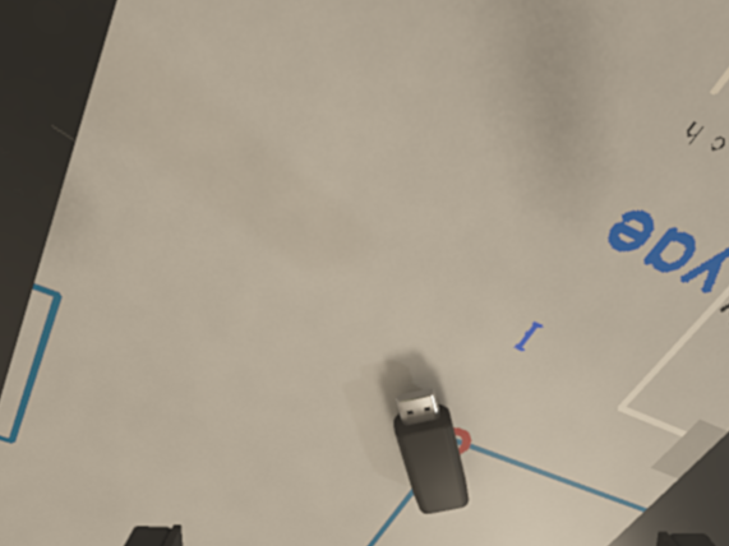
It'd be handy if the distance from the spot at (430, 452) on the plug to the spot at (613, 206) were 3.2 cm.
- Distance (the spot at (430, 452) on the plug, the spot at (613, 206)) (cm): 6.3
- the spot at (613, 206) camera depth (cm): 11.6
